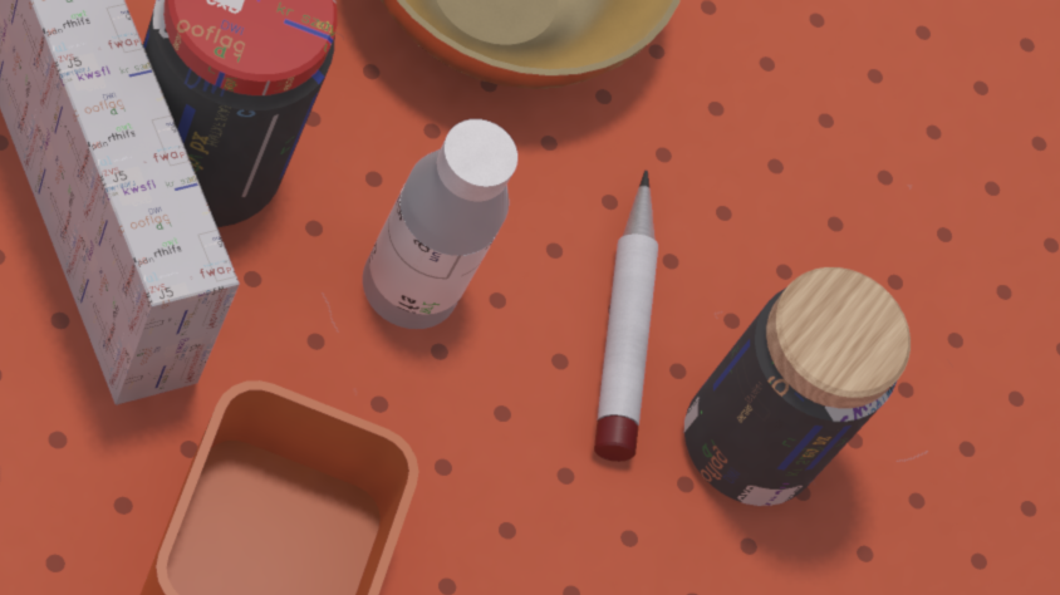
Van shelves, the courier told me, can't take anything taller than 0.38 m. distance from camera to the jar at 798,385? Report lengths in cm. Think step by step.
Physical size ~ 6.1 cm
Endpoints: (742, 335), (851, 436)
Apparent size = sqrt((851 - 742)**2 + (436 - 335)**2) = 149 px
Focal length ~ 3010 px
Distance = focal length * physical size / apparent size = 3010 * 6.1 / 149 = 123.2 cm
